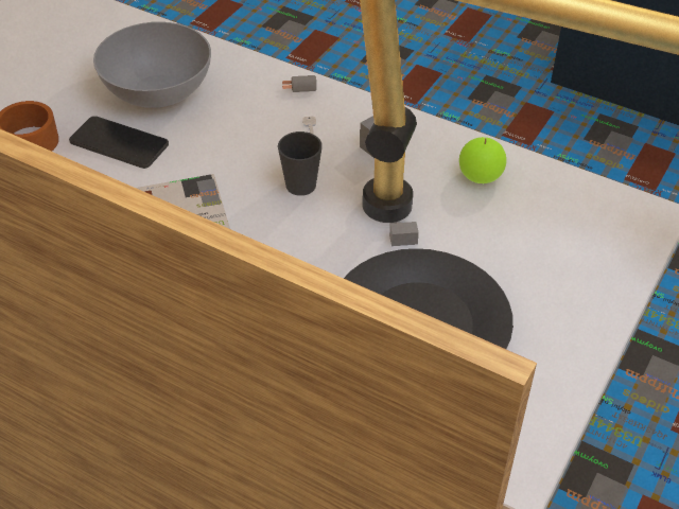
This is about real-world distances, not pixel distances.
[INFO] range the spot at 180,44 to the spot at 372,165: 0.424 m
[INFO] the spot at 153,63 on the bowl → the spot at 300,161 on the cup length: 0.428 m
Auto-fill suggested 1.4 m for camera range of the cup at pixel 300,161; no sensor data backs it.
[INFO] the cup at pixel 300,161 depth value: 1.524 m
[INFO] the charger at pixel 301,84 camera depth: 1.748 m
